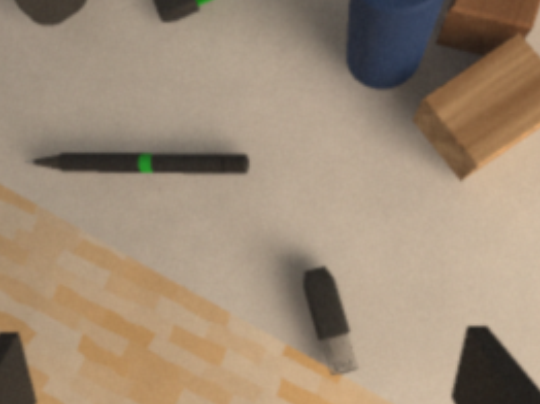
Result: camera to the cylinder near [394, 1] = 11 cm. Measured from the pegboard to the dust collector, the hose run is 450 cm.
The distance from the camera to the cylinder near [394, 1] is 11 cm.
